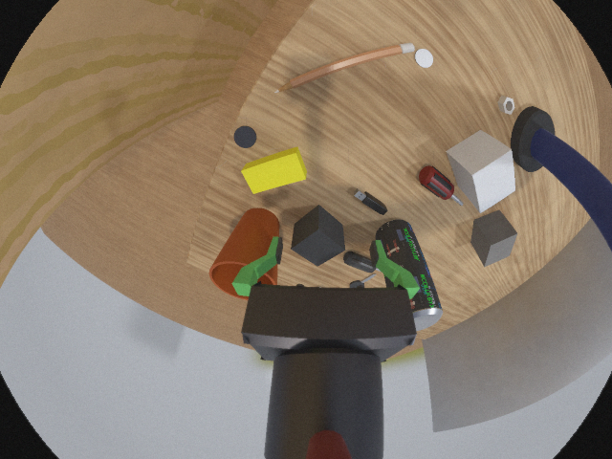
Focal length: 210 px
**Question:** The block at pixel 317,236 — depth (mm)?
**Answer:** I'd estimate 223 millimetres.

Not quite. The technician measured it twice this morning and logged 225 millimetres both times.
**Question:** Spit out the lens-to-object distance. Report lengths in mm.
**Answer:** The answer is 225 millimetres.

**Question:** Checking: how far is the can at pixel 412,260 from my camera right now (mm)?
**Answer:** 202 millimetres from the camera.

